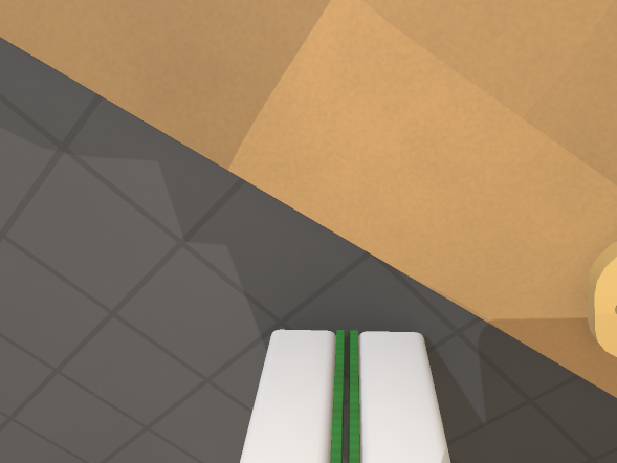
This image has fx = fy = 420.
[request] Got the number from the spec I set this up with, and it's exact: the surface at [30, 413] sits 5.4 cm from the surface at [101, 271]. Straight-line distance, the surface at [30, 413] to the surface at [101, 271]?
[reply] 5.4 cm
